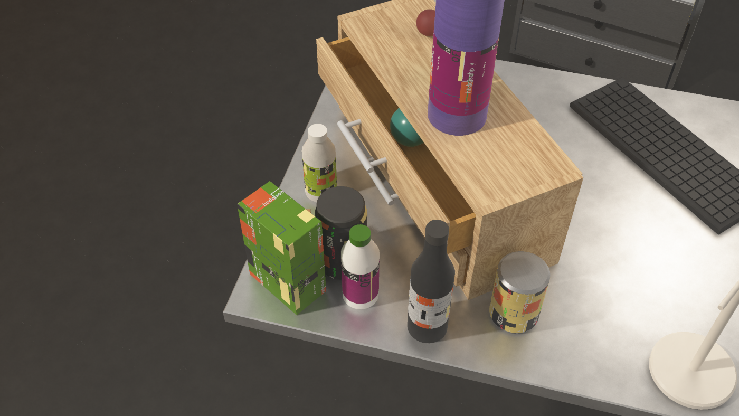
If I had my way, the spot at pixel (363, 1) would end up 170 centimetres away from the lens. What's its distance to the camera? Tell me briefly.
330.5 centimetres from the camera.
